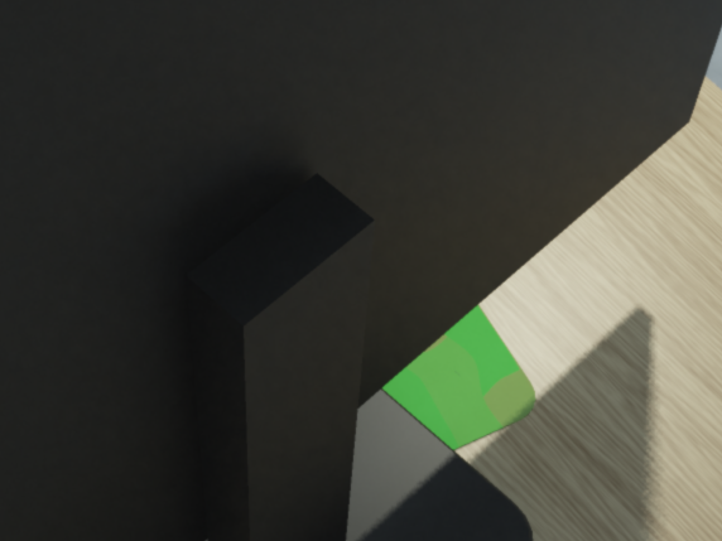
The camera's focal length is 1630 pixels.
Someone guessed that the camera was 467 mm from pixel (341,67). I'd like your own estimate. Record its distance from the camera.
approximately 480 mm
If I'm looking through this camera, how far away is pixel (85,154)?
approximately 406 mm
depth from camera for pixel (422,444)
approximately 761 mm
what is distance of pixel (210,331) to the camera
approximately 498 mm
